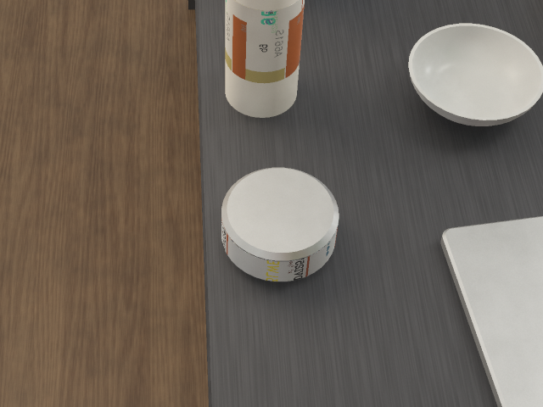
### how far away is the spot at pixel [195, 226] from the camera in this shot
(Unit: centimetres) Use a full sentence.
The distance from the camera to the spot at pixel [195, 226] is 174 cm.

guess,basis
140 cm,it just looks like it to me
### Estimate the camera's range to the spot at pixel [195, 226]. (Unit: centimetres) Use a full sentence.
The camera depth at the spot at pixel [195, 226] is 174 cm.

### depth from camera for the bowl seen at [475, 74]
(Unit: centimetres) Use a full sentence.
The range from the camera to the bowl seen at [475, 74] is 87 cm.

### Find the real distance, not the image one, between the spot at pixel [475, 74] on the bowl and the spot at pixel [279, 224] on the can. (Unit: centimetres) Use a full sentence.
The Euclidean distance from the spot at pixel [475, 74] on the bowl to the spot at pixel [279, 224] on the can measures 25 cm.

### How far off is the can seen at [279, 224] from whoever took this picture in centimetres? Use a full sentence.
The distance from the camera to the can seen at [279, 224] is 73 cm.

